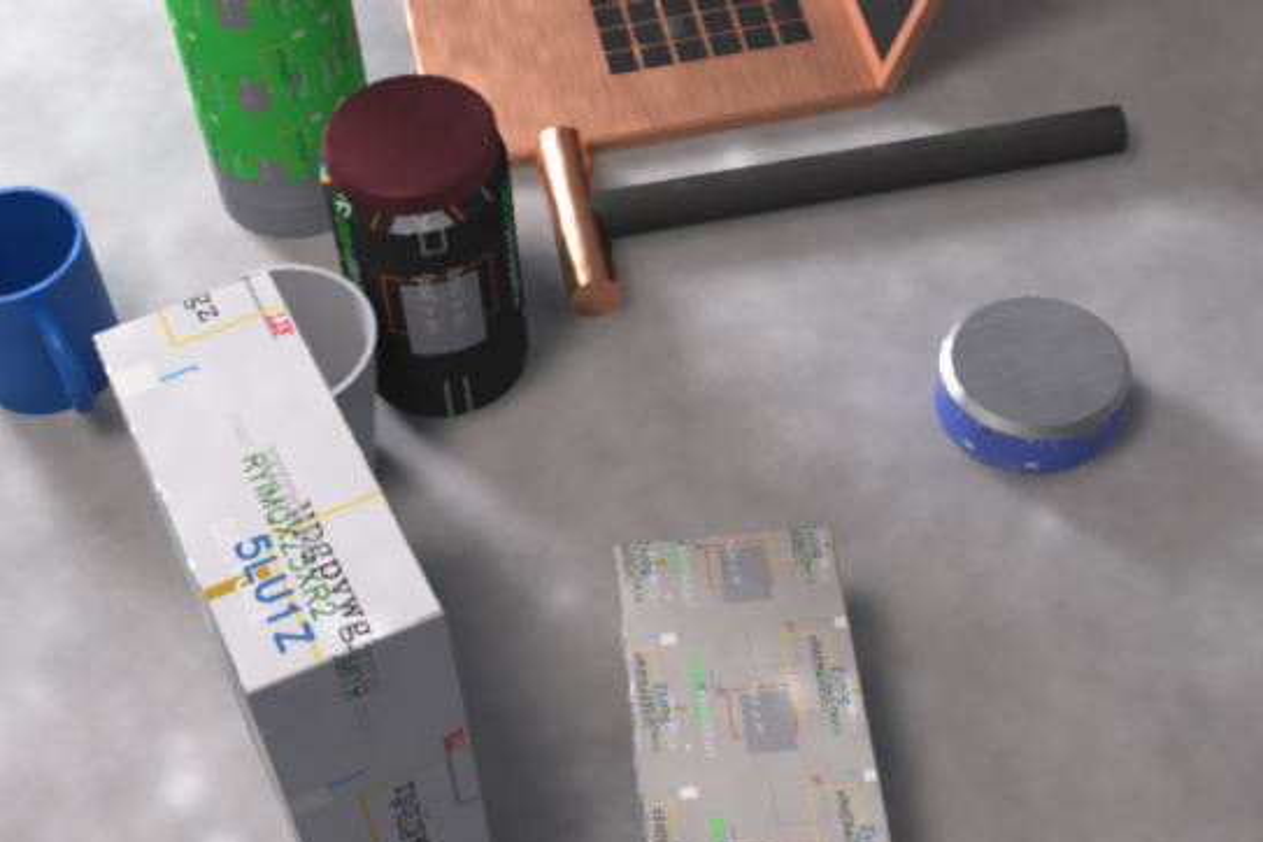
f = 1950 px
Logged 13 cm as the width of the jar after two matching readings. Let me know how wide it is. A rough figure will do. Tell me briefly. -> From what you told me, 13 cm.
